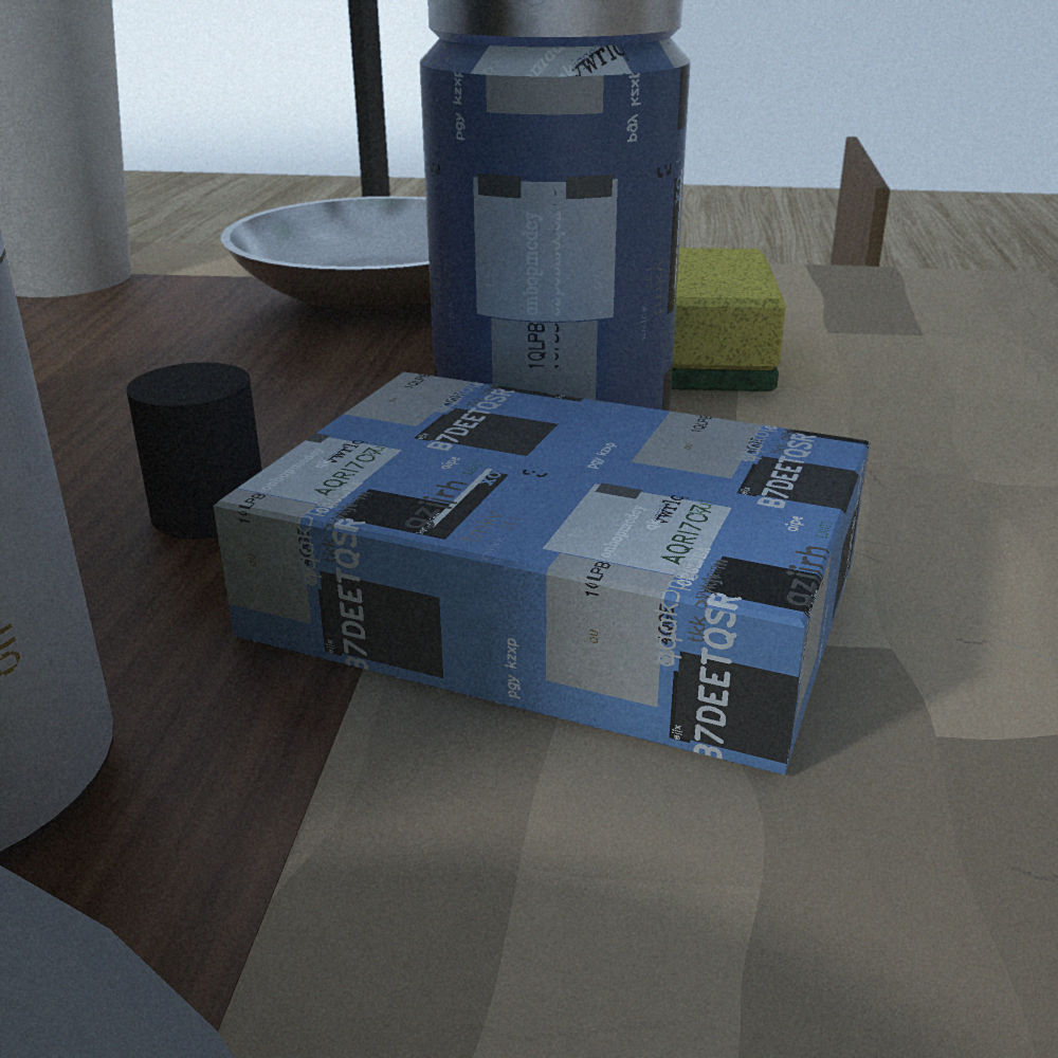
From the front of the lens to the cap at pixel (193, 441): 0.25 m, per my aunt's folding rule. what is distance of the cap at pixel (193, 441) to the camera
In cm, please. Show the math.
Depth ≈ 25.0 cm (given)
So the depth is 25.0 cm.
